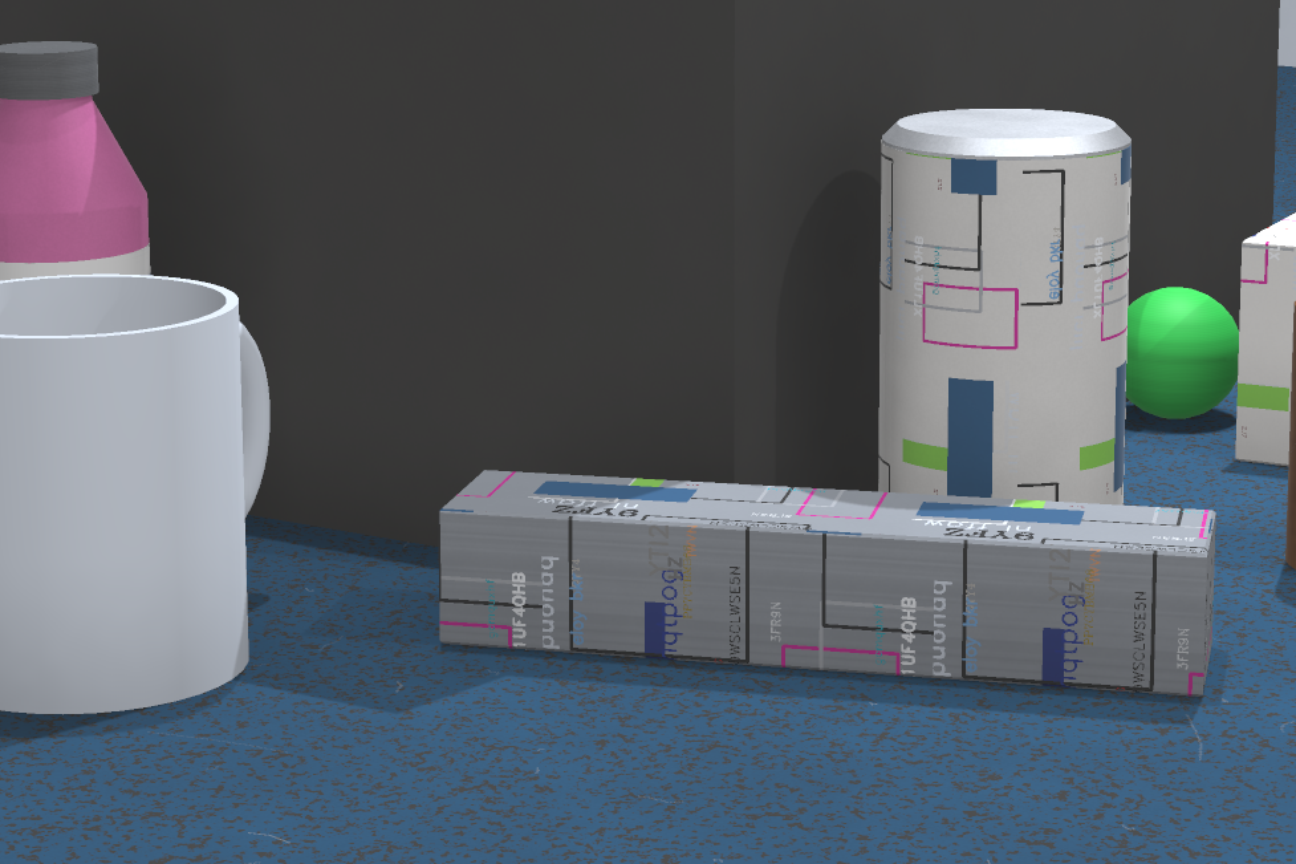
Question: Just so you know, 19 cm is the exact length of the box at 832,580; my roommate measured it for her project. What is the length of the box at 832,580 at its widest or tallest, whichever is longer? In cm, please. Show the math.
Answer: Physical size = 19.0 cm (given)
There's nothing to calculate: the length is 19.0 cm.
